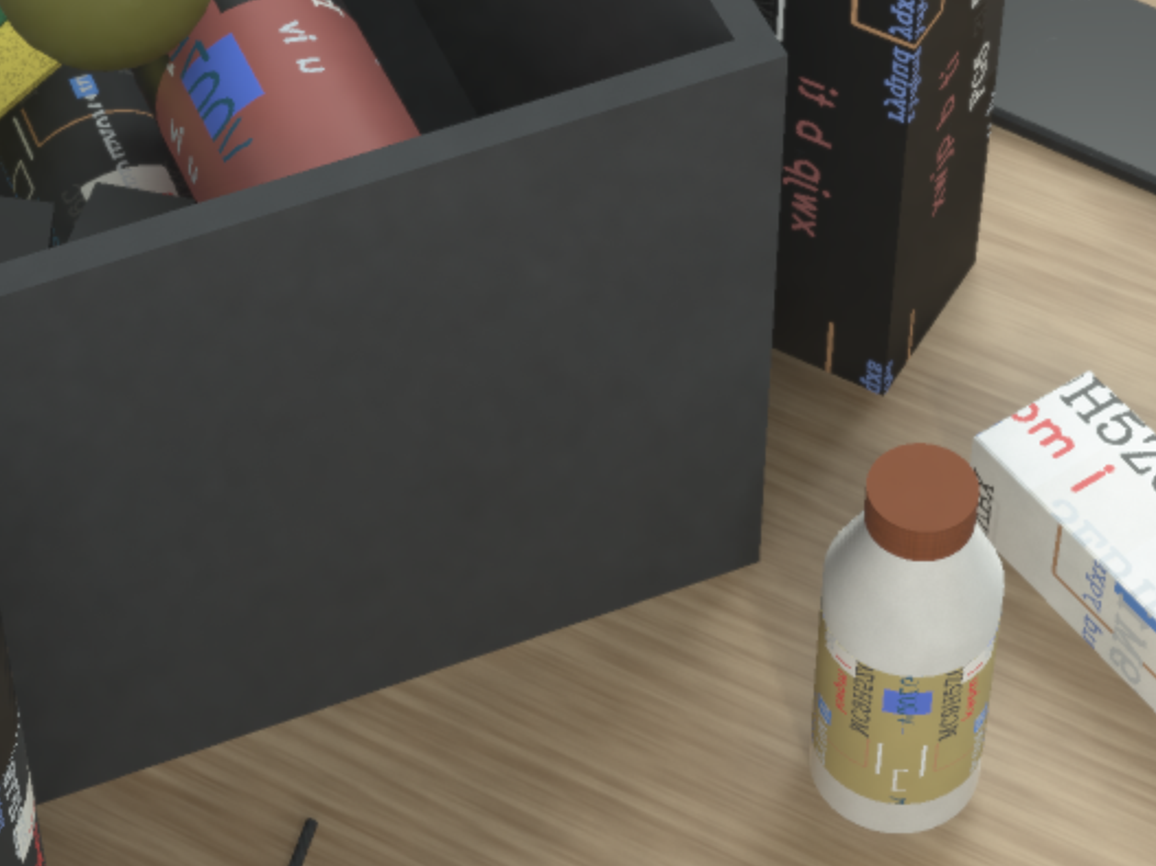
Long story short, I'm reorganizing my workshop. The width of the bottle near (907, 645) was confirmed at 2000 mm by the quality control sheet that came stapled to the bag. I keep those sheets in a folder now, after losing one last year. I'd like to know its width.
About 48 mm, going by the photo. Is 2000 mm a typo?
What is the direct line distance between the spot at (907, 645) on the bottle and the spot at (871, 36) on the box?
179 mm
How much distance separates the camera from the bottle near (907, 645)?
1076 mm
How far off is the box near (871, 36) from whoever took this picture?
1142 mm
